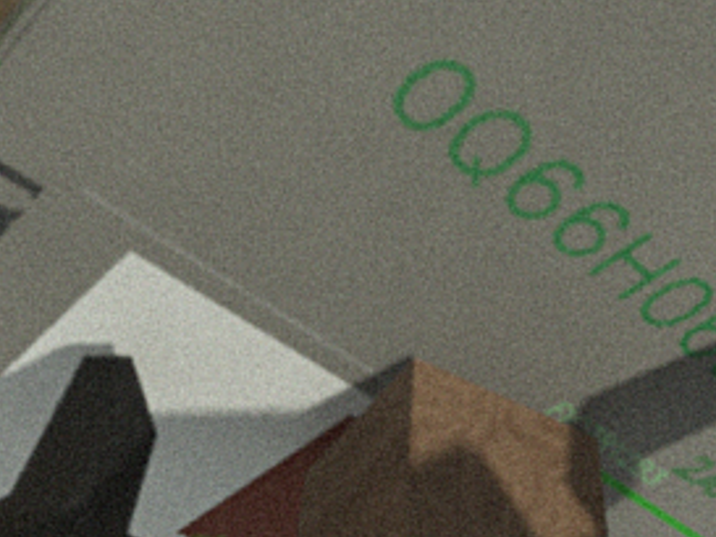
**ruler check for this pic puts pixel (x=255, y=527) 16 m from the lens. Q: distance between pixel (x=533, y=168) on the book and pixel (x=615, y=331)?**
2.7cm

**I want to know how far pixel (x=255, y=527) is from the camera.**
16 m can't be right. It looks like about 15.5cm.

